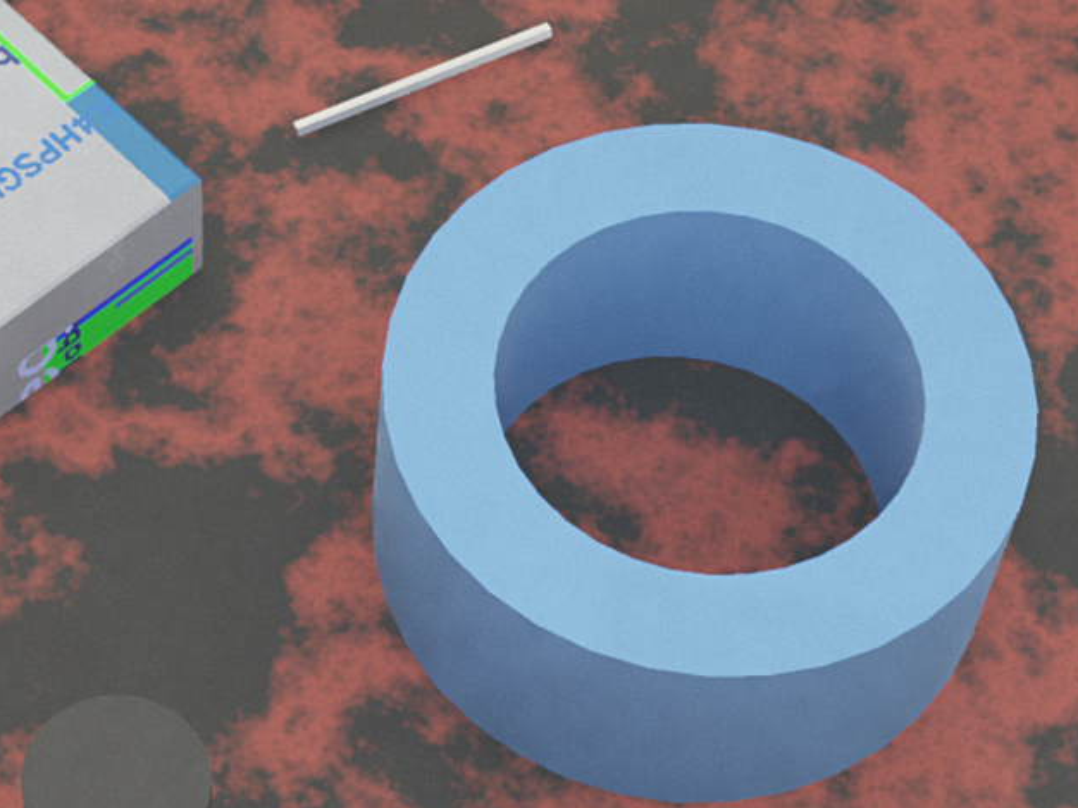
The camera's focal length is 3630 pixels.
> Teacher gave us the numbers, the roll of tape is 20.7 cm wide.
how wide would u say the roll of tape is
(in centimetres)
20.7
